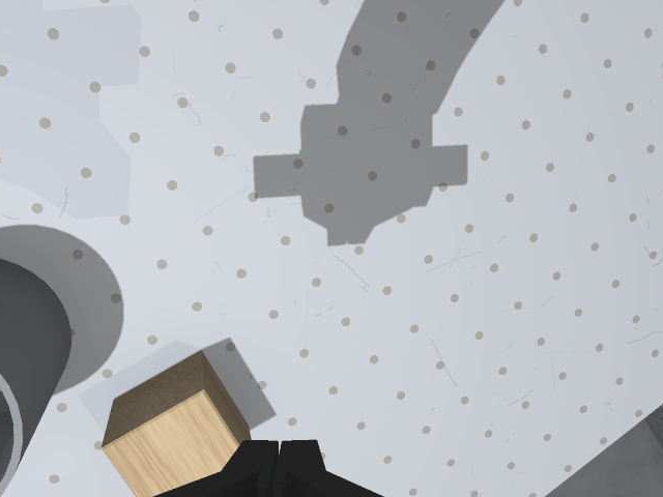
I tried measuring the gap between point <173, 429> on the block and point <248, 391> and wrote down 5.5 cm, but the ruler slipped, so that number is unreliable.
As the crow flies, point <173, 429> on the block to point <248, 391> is 6.8 cm.
